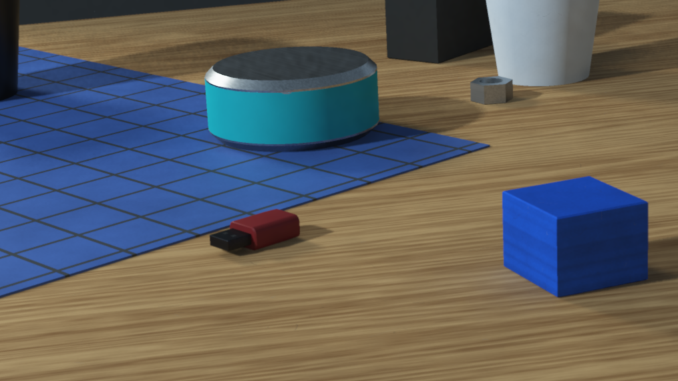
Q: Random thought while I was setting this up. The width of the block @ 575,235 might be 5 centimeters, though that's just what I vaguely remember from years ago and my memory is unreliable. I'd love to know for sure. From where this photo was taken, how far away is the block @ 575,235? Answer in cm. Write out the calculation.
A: Real span ≈ 5.5 cm
Endpoints: (503, 248), (647, 223)
Span in the image = √((647 - 503)² + (248 - 223)²) = 146 px
Focal length ≈ 1740 px
Distance from the camera = focal length × real span / span in the image = 1740 × 5.5 / 146 = 65.5 cm
